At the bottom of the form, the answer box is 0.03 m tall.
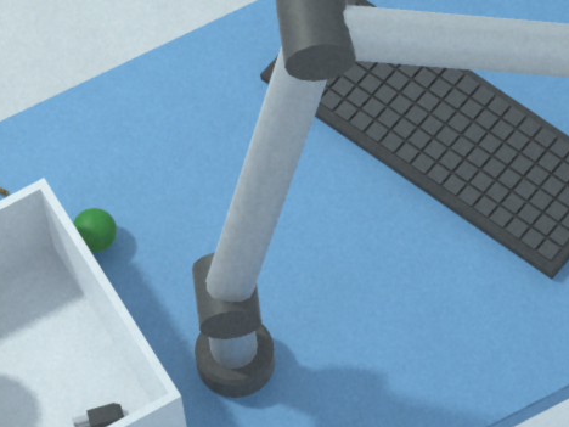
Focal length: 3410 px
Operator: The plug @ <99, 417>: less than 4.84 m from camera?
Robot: yes
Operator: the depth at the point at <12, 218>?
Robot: approx. 3.19 m
